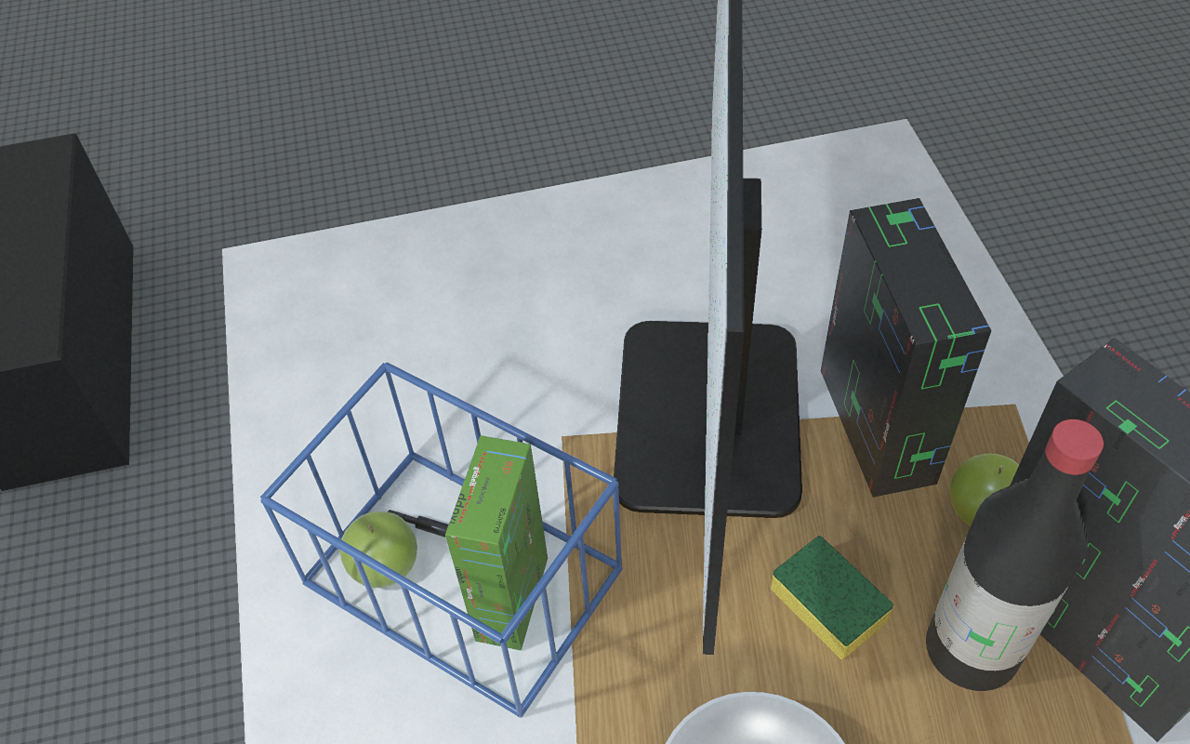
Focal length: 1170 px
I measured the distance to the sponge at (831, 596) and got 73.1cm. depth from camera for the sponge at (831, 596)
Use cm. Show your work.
Depth ≈ 73.1 cm, as given
There's nothing to calculate: the depth is 73.1 cm.
